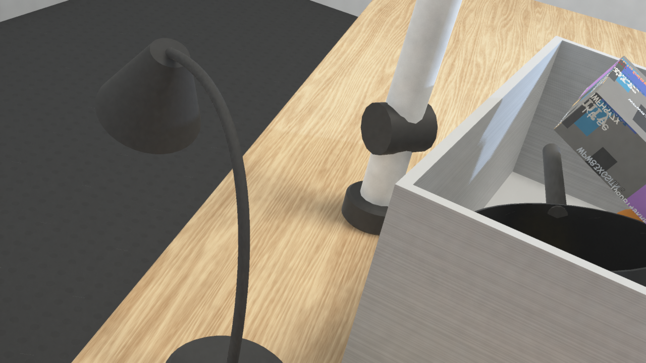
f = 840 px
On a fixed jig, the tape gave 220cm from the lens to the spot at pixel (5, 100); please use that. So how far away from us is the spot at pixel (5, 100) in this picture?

220cm.

